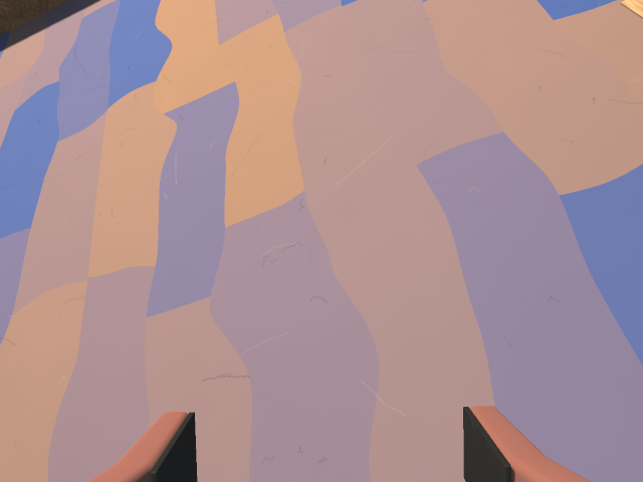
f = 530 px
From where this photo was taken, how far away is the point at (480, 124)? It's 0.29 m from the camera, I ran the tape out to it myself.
0.29 m
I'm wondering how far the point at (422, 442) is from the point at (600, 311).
0.09 m
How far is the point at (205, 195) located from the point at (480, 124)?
0.173 m
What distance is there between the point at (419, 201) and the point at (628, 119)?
0.106 m
